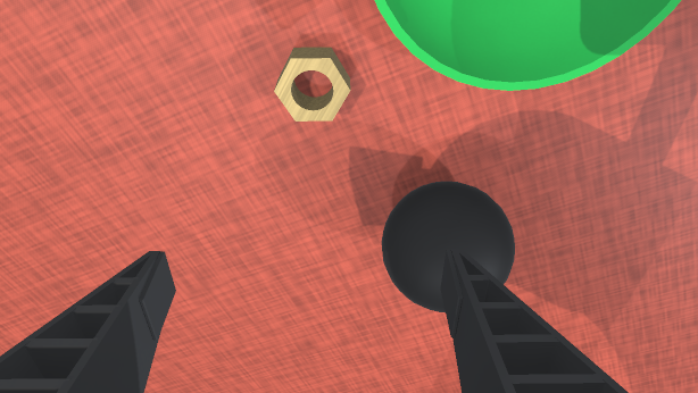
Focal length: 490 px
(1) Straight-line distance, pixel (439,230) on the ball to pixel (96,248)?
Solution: 176 mm
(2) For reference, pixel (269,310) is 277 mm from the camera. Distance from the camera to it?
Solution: 277 mm
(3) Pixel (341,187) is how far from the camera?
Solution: 231 mm
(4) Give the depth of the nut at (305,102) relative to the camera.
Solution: 198 mm
